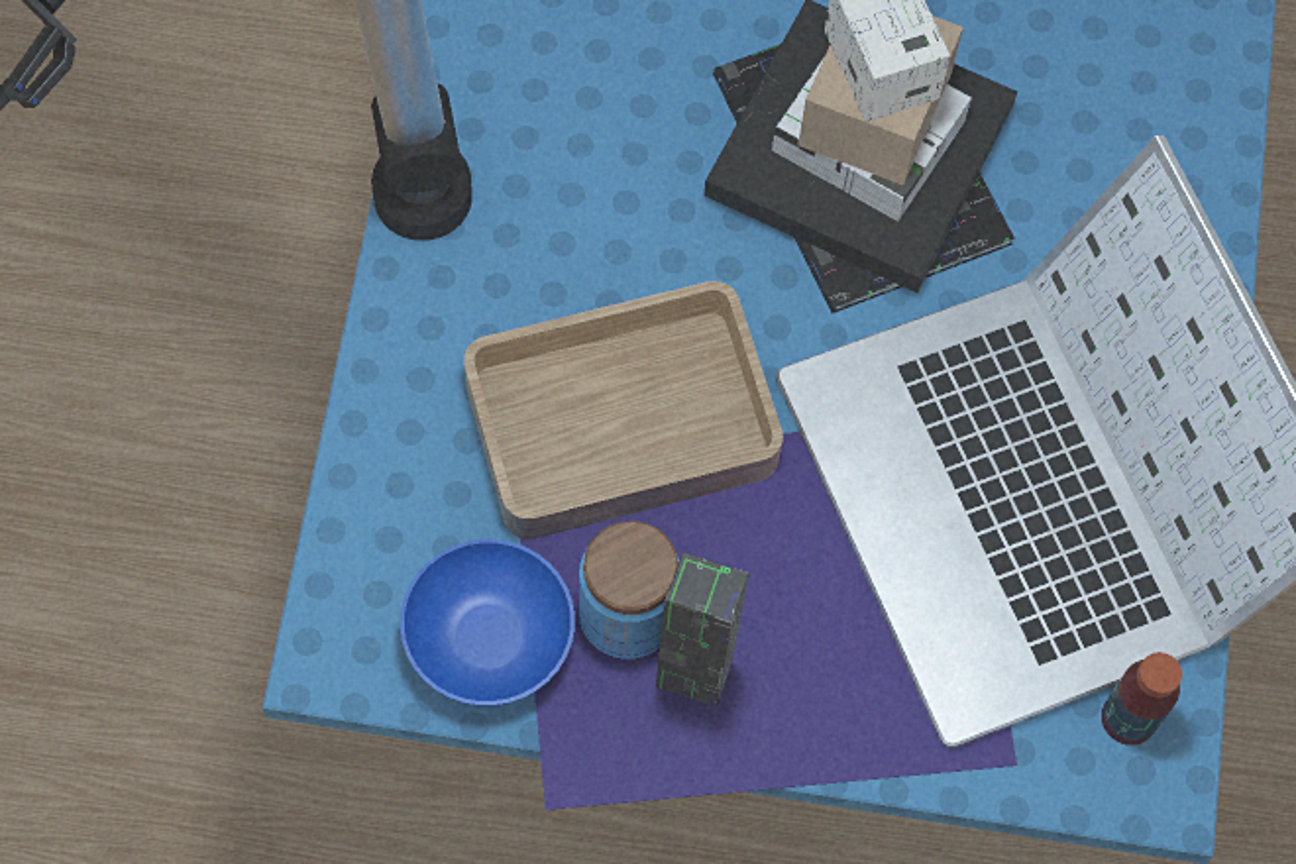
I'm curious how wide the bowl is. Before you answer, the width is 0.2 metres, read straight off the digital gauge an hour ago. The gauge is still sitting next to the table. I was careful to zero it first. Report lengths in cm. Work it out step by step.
True span: about 20.0 cm (from the question)
Answer: 20.0 cm
